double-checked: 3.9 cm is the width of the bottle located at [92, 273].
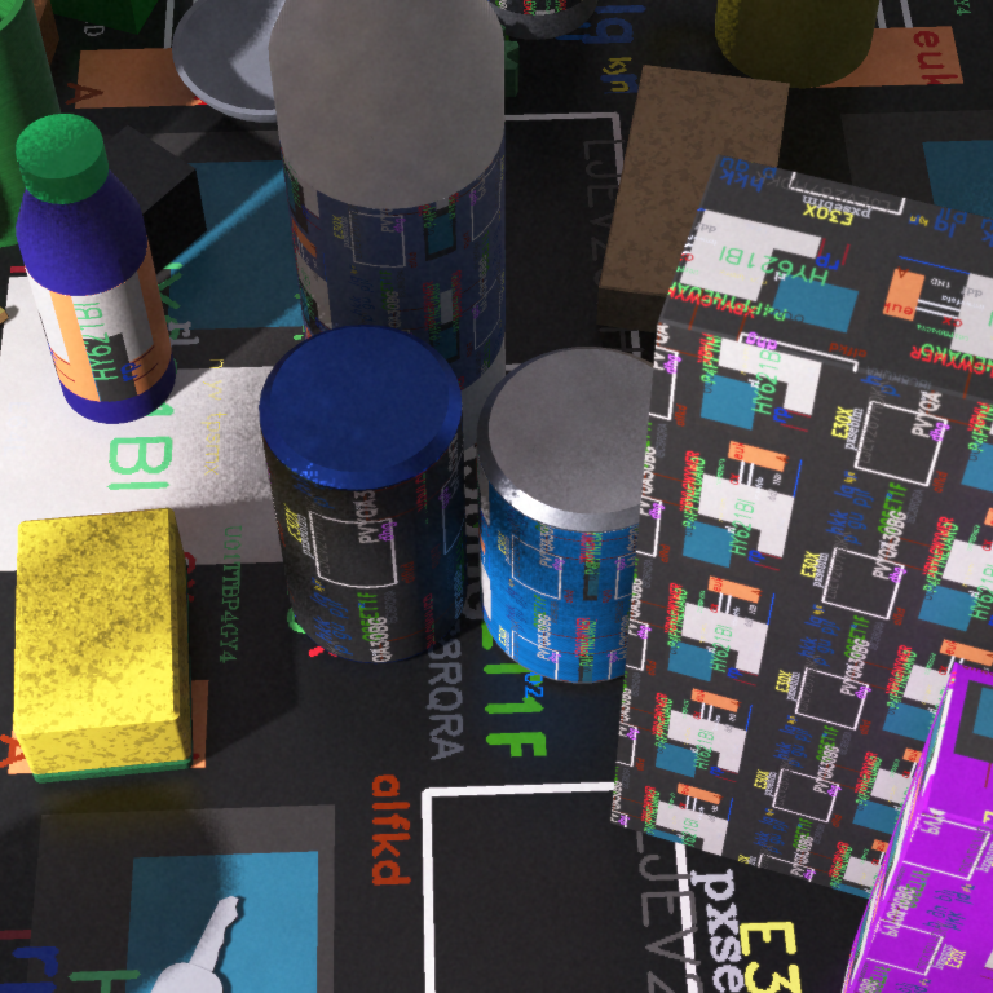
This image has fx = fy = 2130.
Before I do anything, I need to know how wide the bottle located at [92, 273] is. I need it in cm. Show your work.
Actual size = 3.9 cm (given)
So the width is 3.9 cm.
